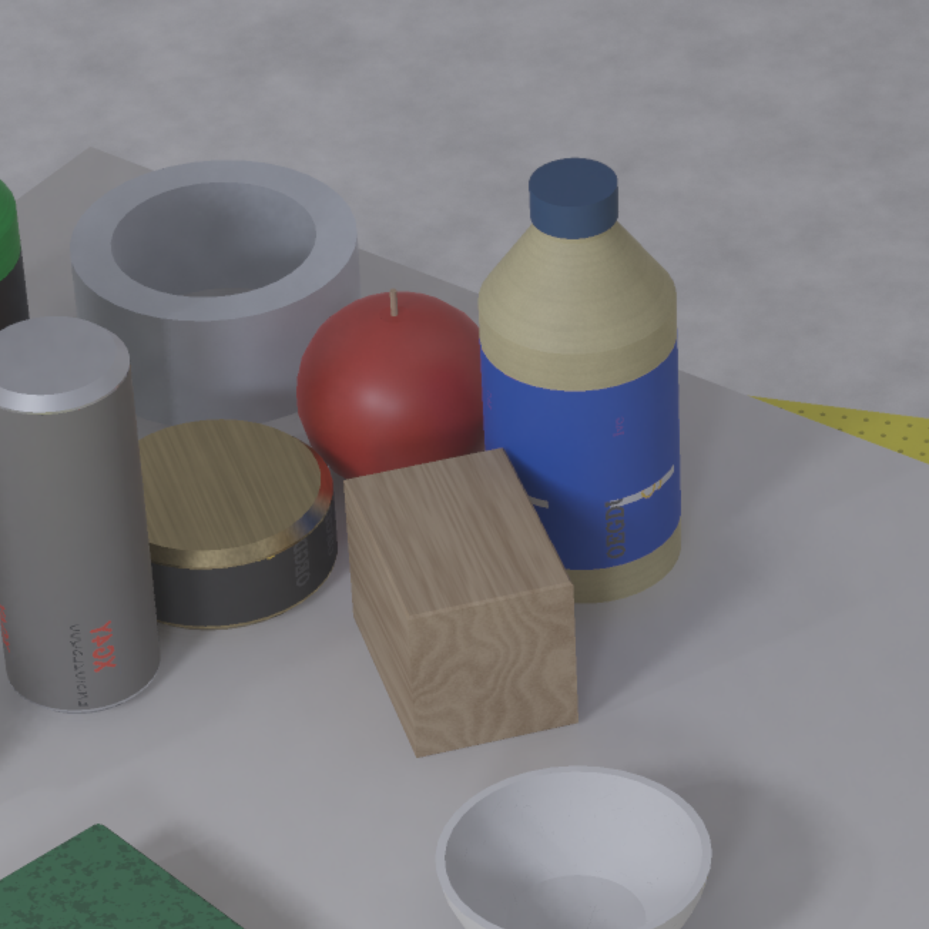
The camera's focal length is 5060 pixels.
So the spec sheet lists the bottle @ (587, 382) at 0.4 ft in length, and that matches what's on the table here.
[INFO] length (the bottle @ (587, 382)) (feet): 0.4
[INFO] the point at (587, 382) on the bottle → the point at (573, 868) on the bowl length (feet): 0.4
